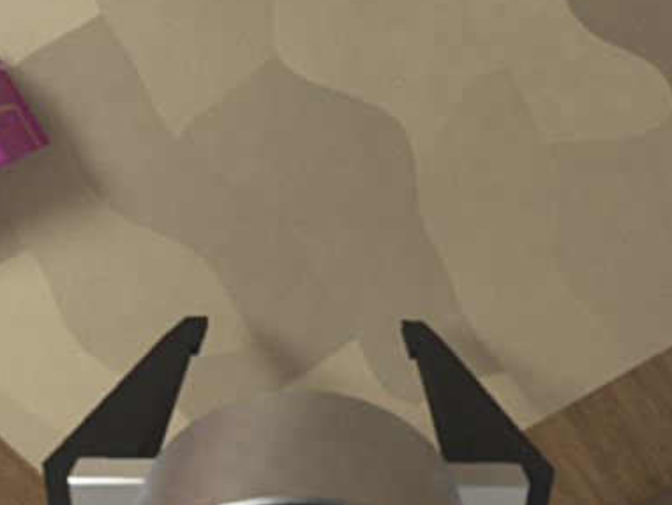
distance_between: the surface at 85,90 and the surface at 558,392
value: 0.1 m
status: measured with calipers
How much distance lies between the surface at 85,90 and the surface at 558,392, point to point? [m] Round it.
0.1 m
